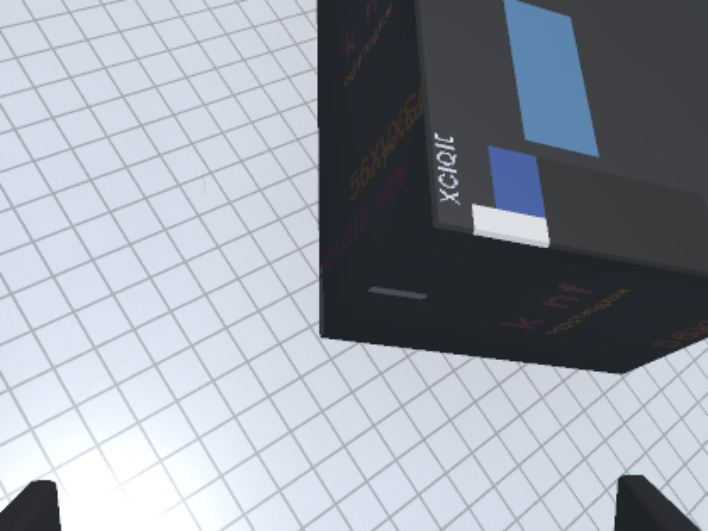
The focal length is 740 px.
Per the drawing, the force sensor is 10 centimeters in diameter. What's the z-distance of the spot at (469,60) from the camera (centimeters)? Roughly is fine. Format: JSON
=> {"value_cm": 17}
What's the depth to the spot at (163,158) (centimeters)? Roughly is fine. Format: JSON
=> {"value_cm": 20}
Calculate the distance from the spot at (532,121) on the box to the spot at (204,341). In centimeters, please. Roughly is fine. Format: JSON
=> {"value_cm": 9}
